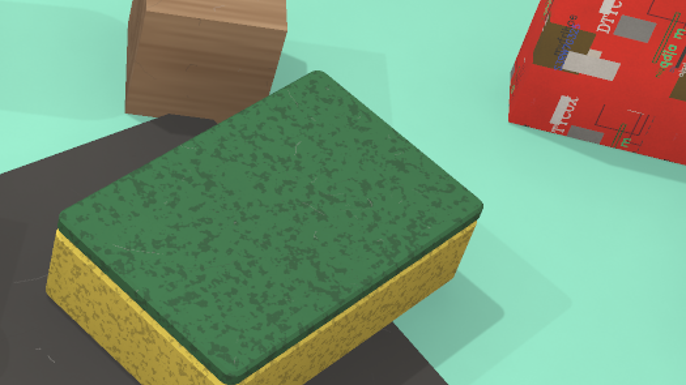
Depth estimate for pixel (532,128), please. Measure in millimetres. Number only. 663
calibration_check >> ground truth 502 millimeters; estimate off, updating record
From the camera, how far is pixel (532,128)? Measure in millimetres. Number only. 502
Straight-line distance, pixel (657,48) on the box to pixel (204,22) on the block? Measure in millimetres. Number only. 119
